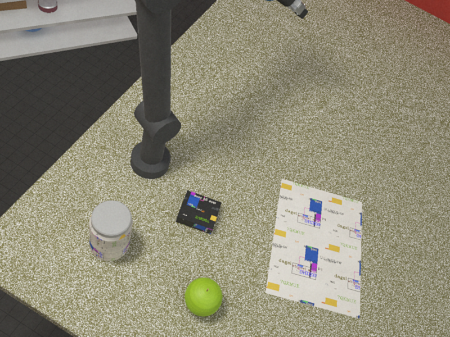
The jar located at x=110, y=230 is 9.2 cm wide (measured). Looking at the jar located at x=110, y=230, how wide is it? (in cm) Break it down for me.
Real span = 9.2 cm (from the question)
No estimate is needed, so the answer is 9.2 cm.
